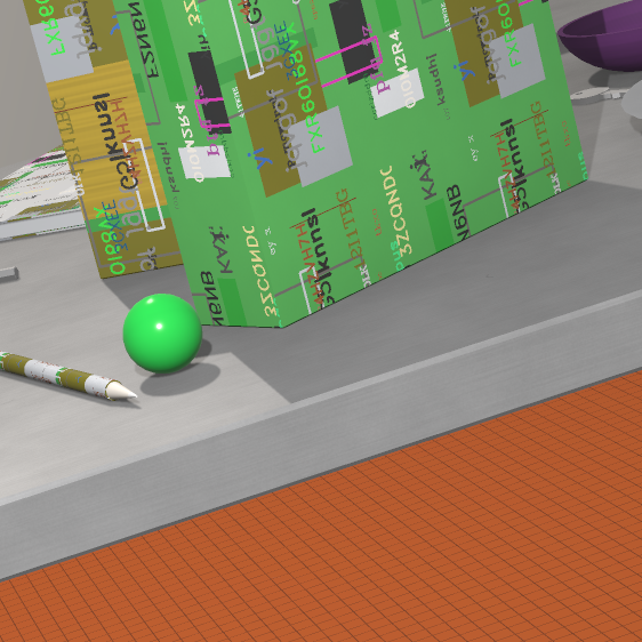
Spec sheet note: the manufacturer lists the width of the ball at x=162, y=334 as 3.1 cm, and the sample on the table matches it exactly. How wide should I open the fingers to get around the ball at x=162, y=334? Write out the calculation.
Real span = 3.1 cm (your figure)
There's nothing to calculate: the width is 3.1 cm.
